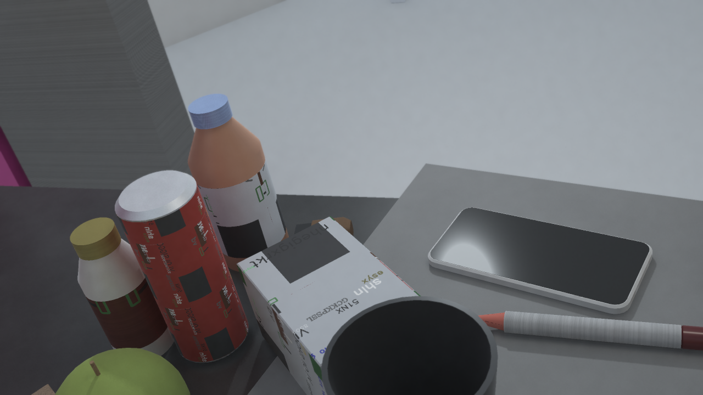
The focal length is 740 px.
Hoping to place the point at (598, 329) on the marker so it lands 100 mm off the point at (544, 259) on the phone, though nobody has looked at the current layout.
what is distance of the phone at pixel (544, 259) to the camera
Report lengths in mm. 532
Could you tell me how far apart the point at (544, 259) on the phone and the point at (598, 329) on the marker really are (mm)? 80
